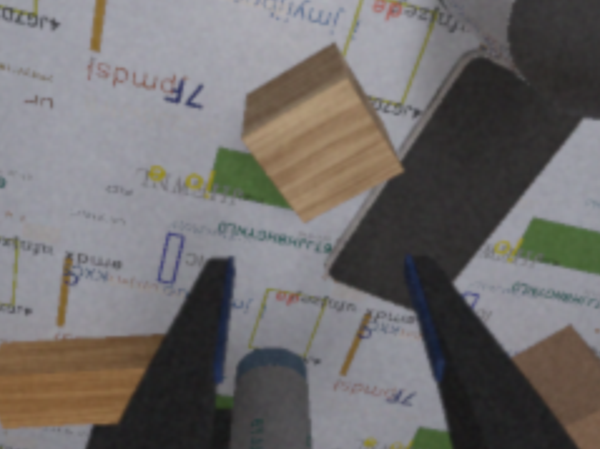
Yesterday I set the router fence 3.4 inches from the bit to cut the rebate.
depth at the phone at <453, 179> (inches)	12.3
